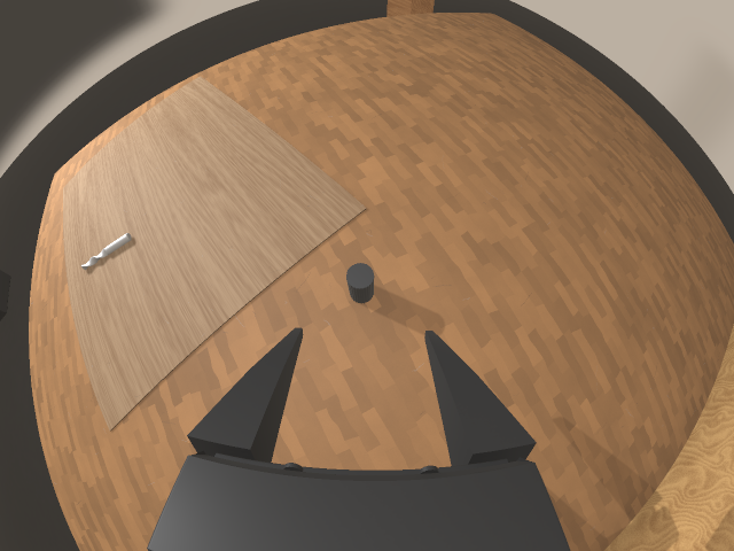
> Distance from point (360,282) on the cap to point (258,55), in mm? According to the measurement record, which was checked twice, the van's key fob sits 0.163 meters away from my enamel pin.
about 481 millimetres
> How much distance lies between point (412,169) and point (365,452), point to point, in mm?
about 245 millimetres
